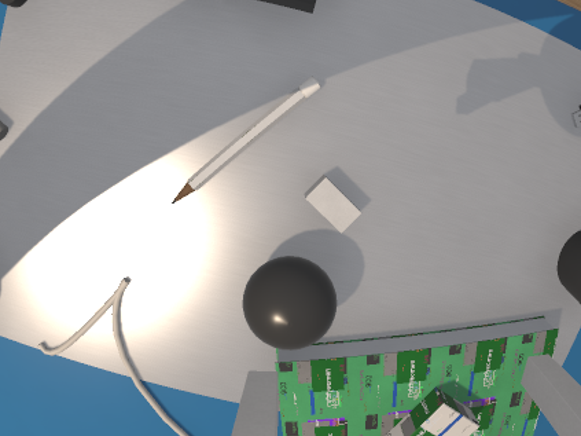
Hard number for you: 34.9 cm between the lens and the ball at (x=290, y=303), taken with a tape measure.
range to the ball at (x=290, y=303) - 34.9 cm.
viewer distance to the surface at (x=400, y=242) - 42.3 cm.
